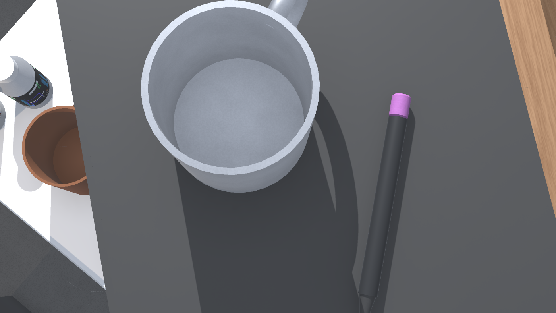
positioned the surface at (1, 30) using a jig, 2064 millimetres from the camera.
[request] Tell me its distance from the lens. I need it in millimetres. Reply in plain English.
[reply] Depth: 2064 millimetres.
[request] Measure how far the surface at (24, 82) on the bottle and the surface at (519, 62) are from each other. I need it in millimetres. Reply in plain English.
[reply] I get 586 millimetres.
